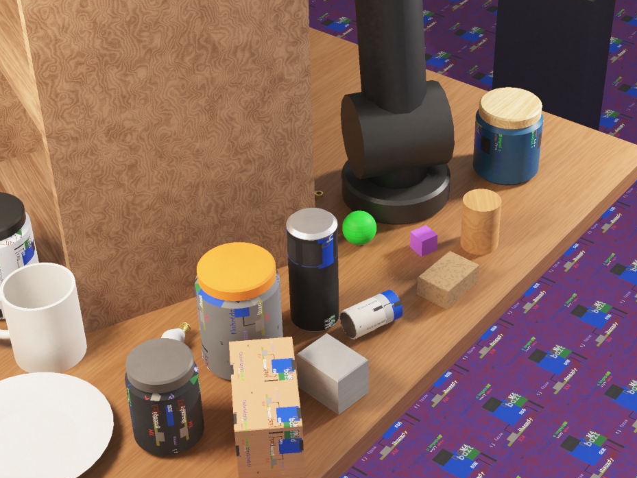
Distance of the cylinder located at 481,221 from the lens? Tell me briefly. Depth: 146.7 cm.
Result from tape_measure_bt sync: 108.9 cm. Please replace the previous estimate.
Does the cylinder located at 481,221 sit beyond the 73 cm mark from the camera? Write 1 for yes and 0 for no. 1
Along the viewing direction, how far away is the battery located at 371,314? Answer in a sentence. The camera is 102.1 cm from the battery located at 371,314.
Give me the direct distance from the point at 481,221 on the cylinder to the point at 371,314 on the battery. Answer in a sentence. It comes to 13.8 cm.
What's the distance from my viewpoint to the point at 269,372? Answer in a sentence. That's 92.6 cm.
